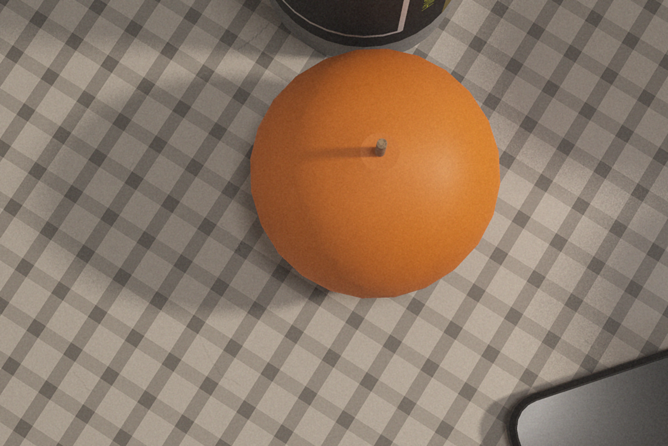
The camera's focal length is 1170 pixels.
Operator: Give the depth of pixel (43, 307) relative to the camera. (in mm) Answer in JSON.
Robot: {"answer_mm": 340}
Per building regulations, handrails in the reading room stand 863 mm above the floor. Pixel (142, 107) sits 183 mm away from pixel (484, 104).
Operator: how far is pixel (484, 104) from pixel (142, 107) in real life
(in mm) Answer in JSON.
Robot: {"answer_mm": 183}
